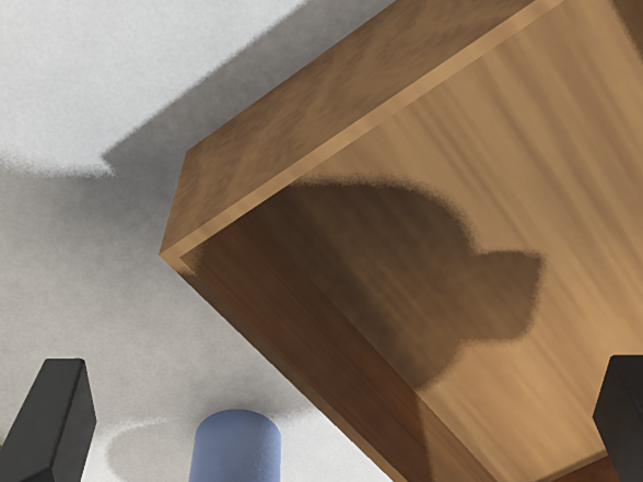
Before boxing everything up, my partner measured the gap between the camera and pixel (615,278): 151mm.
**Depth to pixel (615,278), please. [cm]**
15.1 cm

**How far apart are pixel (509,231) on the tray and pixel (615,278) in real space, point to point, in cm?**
~2.4 cm

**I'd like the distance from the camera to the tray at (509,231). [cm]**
~14.5 cm

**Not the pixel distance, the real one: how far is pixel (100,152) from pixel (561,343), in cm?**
~9.6 cm

